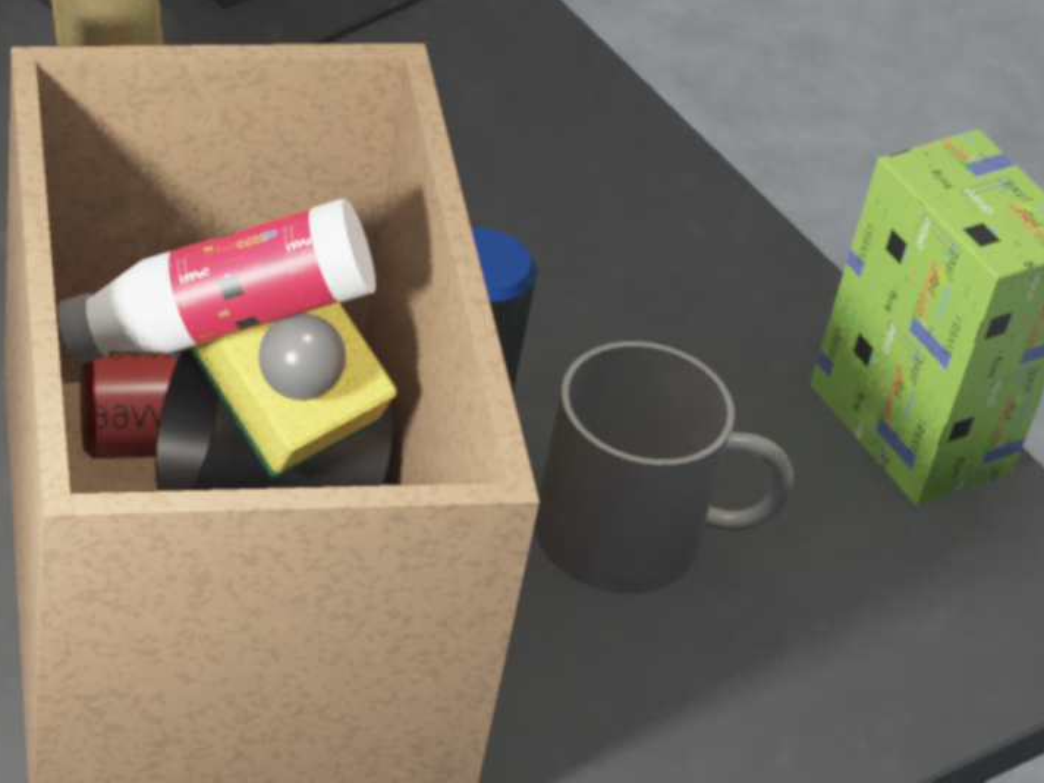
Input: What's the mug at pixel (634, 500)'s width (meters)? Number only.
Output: 0.12
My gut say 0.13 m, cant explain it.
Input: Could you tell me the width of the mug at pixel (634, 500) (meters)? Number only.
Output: 0.12
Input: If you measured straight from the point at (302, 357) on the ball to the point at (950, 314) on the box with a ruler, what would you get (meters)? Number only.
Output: 0.35
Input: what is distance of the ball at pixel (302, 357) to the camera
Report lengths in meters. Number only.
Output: 1.21
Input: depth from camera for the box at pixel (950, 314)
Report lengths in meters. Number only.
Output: 1.34
